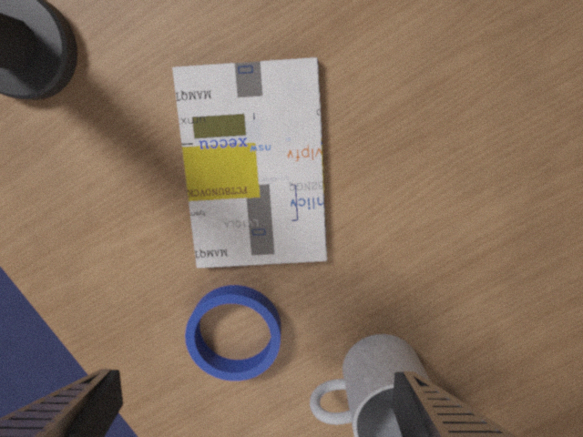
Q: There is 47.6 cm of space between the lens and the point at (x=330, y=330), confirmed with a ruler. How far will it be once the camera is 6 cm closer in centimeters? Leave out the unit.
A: 41.6
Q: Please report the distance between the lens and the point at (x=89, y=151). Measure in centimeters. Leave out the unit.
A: 43.3
